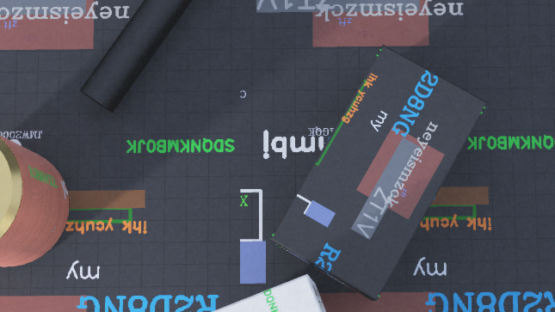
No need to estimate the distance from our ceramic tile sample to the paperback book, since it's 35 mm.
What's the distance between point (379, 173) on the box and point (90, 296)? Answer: Looks like 203 mm.
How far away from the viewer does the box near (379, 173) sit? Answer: 595 mm from the camera.
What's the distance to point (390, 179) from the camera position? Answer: That's 594 mm.
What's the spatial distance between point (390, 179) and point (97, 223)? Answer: About 196 mm, straight-line.
